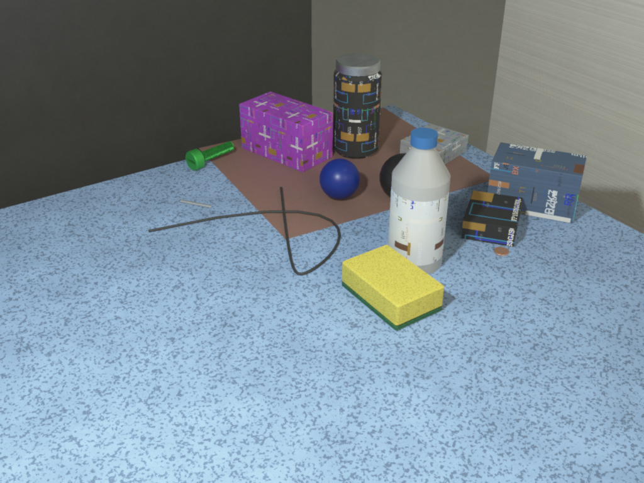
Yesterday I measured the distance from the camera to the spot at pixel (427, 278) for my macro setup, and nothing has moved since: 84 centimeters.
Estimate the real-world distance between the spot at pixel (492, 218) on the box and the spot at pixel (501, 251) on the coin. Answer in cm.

4.6

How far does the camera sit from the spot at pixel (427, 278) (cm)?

84

